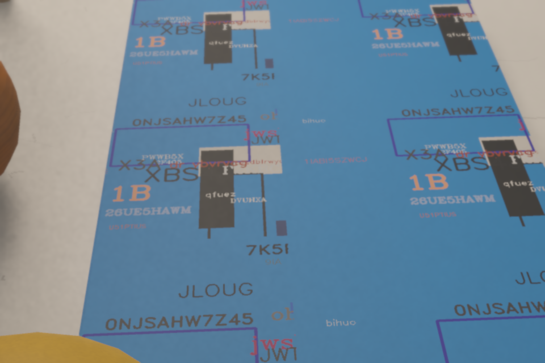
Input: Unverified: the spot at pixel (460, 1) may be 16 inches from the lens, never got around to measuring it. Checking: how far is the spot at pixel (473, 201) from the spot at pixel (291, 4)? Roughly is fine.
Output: Around 5 inches
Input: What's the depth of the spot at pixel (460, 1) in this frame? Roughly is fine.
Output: Around 15 inches
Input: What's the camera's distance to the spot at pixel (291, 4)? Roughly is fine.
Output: Around 15 inches
